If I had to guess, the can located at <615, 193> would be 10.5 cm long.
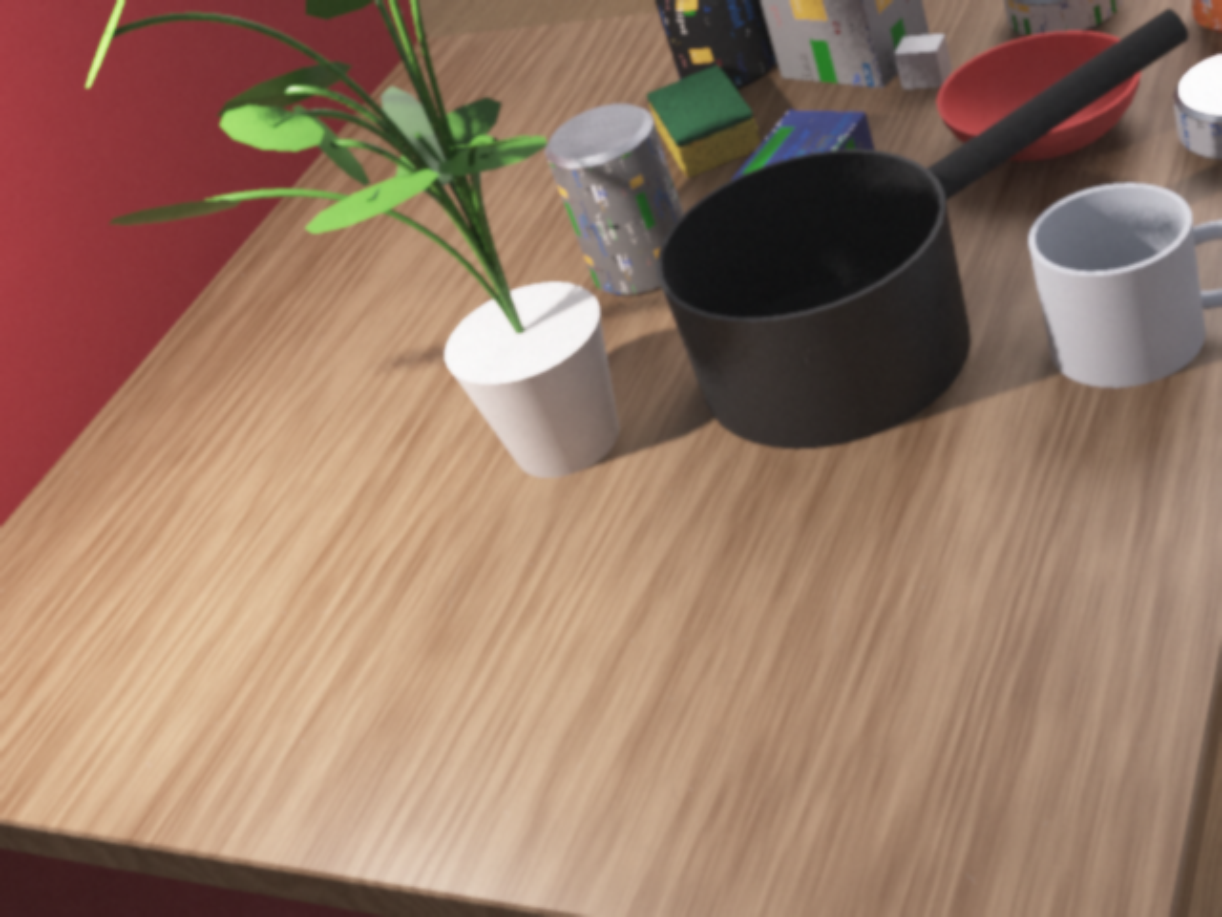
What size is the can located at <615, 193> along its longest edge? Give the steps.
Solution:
Distance from the camera ≈ 116.7 cm
Edges: (589, 112), (656, 289)
Size in the image = sqrt((656 - 589)^2 + (289 - 112)^2) = 189 px
Focal length ≈ 1750 px
Physical size = distance from the camera * size in the image / focal length = 116.7 * 189 / 1750 = 12.6 cm
